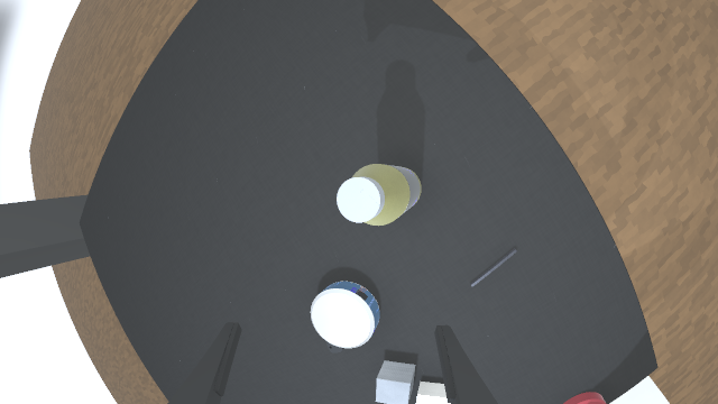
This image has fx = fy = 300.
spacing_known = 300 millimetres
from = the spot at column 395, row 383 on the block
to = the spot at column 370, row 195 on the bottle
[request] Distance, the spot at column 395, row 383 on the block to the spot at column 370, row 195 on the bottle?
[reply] From what you told me, 300 millimetres.
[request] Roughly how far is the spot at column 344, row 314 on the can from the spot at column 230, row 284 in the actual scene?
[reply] It comes to 242 millimetres.
